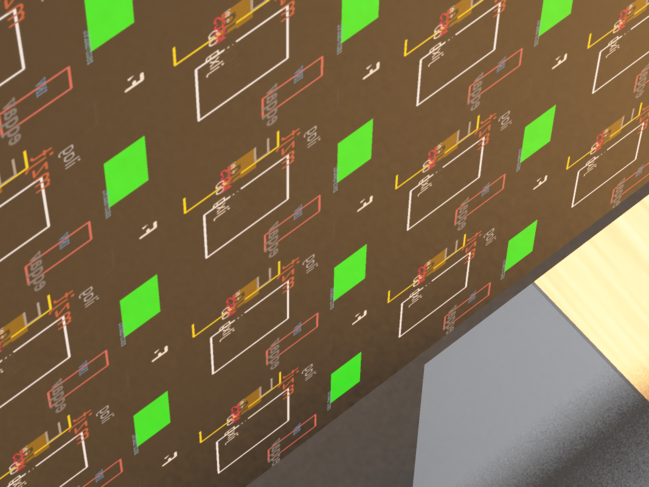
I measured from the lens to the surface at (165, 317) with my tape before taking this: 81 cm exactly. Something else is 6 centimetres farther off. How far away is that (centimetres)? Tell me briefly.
That would be 87 centimetres.
